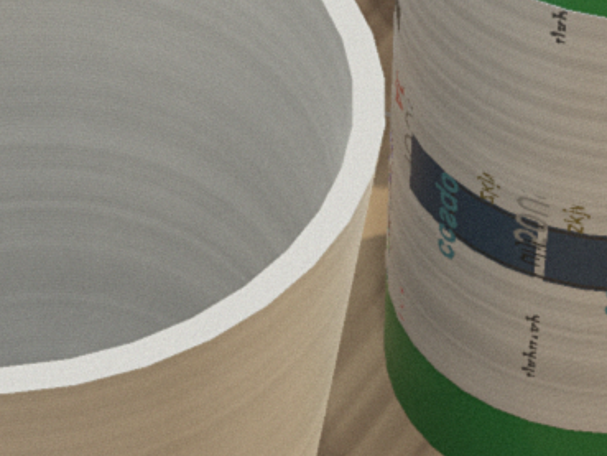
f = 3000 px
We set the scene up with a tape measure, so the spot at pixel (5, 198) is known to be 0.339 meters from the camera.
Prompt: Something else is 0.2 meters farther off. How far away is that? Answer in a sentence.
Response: Going by the figure you gave, it's 0.539 meters.

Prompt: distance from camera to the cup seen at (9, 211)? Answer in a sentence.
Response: The camera depth at the cup seen at (9, 211) is 0.34 meters.

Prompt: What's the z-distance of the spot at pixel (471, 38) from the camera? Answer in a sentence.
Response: The spot at pixel (471, 38) sits 0.322 meters from the camera.

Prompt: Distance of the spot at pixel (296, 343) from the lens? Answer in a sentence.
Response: Measured from the camera, the spot at pixel (296, 343) is 0.282 meters away.

